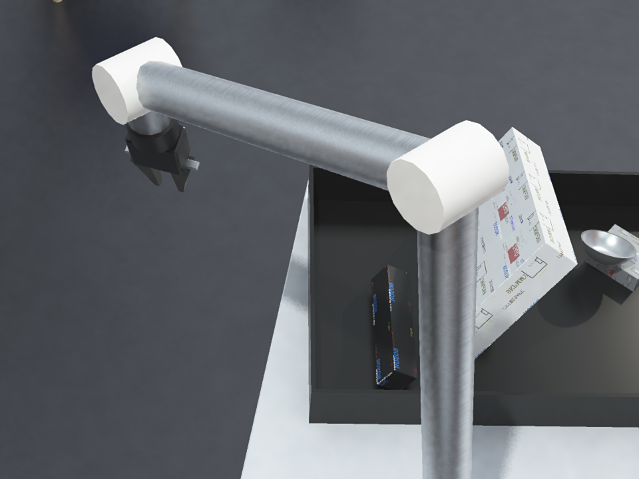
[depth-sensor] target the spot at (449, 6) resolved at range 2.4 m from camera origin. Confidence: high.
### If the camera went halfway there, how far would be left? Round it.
1.2 m

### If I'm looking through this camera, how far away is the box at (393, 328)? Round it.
about 1.1 m

